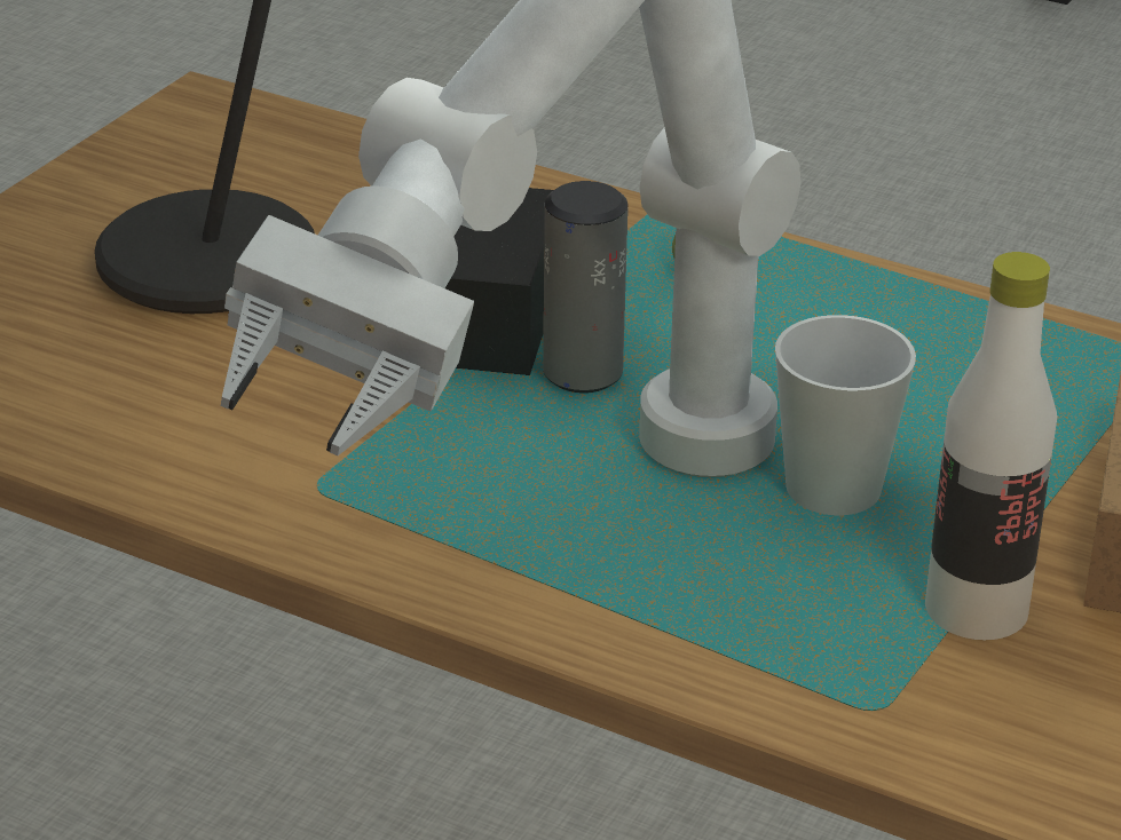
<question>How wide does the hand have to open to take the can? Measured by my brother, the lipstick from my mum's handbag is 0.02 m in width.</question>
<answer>0.05 m.</answer>
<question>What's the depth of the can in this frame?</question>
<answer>1.56 m.</answer>
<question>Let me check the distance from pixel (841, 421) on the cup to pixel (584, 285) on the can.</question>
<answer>0.21 m.</answer>
